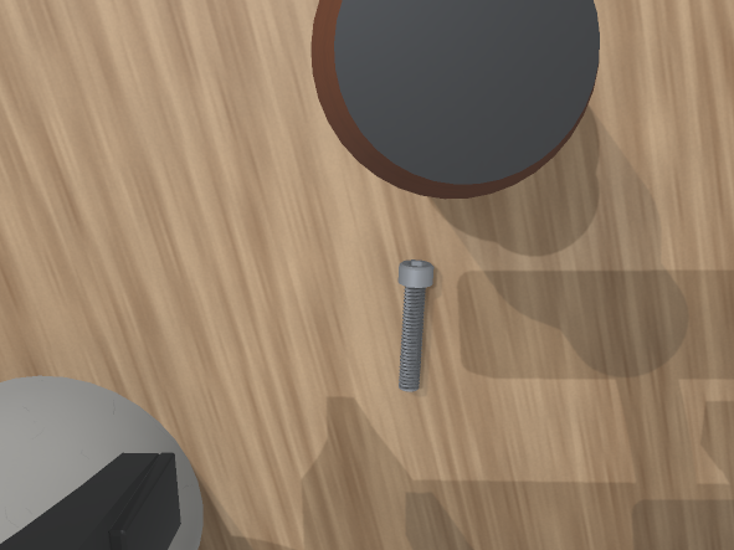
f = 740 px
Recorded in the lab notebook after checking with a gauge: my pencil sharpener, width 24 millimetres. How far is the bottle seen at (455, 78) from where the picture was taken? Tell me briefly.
Around 84 millimetres.
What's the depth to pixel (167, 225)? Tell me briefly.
Roughly 203 millimetres.
